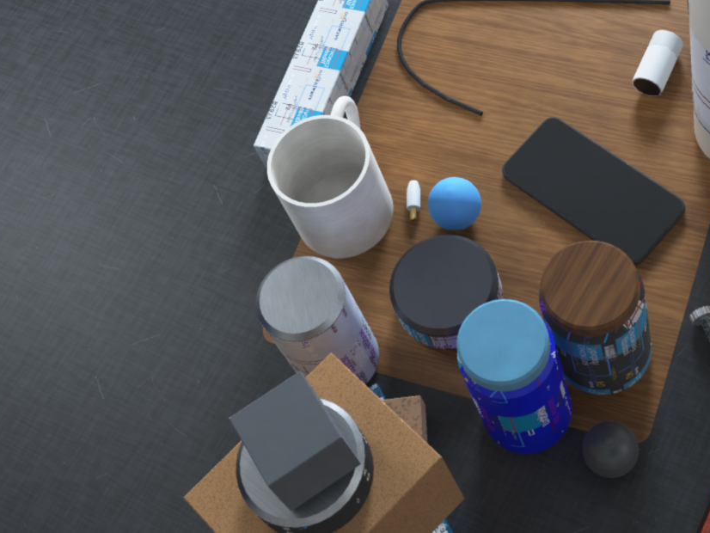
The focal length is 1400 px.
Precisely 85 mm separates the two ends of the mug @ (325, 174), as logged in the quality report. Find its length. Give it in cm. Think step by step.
Real size ≈ 8.5 cm, as given
No estimate is needed, so the answer is 8.5 cm.
